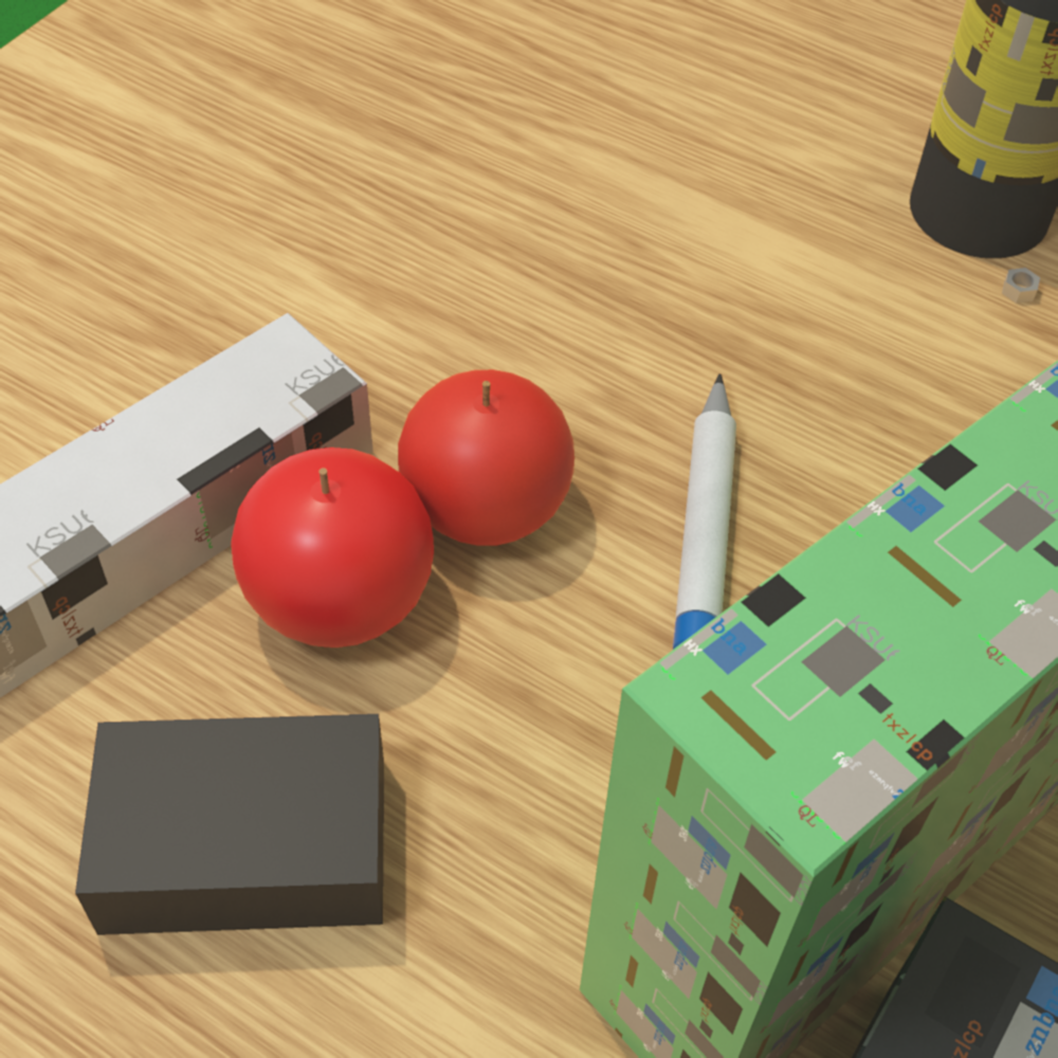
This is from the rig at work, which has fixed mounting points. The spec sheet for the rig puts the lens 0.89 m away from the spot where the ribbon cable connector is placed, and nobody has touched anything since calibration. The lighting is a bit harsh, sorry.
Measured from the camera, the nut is 0.637 m away.
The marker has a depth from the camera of 0.545 m.
